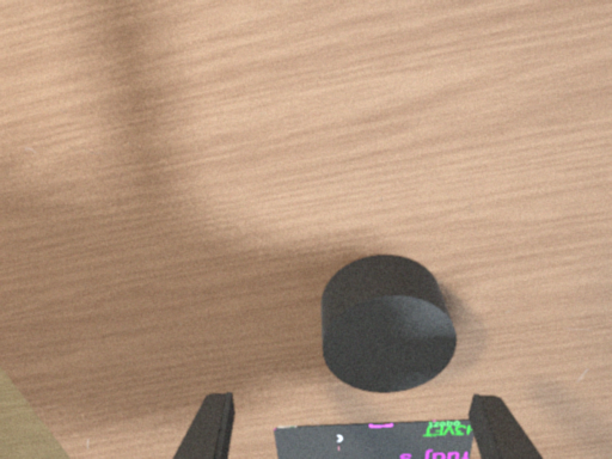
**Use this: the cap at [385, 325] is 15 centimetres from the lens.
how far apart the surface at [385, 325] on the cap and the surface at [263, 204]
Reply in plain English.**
The direct distance between the surface at [385, 325] on the cap and the surface at [263, 204] works out to 5.3 centimetres.

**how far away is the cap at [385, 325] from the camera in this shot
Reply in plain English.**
The distance from the camera to the cap at [385, 325] is 15 centimetres.

